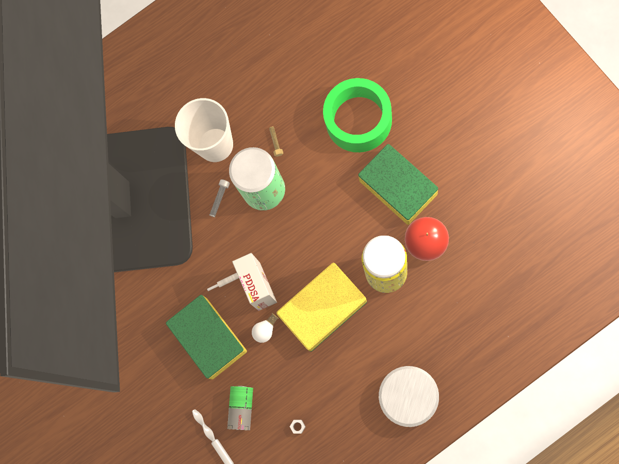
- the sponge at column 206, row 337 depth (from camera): 142 centimeters
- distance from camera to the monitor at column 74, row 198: 120 centimeters
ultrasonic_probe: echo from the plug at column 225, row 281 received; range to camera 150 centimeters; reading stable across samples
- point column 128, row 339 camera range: 151 centimeters
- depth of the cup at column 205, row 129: 155 centimeters
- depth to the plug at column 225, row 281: 150 centimeters
